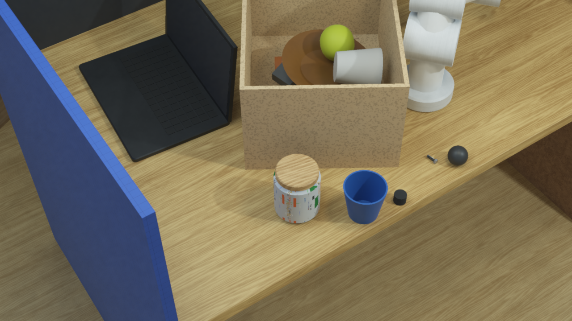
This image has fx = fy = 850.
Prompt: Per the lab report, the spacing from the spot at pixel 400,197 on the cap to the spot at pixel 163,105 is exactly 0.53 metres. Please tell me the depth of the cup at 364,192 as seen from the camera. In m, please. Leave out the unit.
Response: 1.59

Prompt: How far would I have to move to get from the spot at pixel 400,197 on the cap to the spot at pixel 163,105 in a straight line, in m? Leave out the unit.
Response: 0.53

